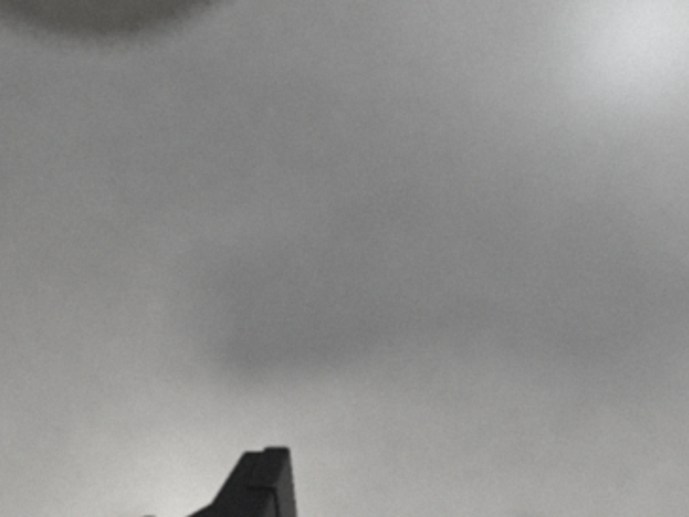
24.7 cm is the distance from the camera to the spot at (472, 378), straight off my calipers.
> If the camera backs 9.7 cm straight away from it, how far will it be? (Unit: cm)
34.4 cm
